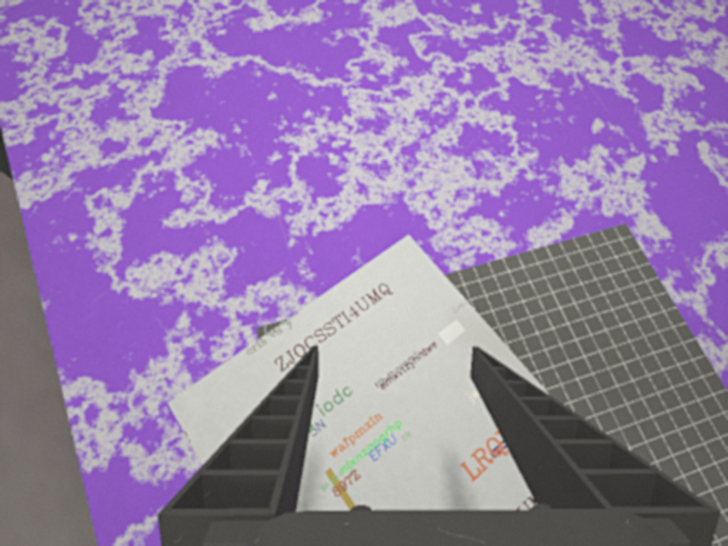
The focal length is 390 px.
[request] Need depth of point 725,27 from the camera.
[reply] 413 millimeters.
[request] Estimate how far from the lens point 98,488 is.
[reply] 241 millimeters.
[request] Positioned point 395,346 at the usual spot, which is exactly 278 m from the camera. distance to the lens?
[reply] About 278 millimeters, going by the photo. Is 278 m a typo?
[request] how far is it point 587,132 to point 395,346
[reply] 268 millimeters.
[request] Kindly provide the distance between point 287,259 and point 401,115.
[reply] 172 millimeters.
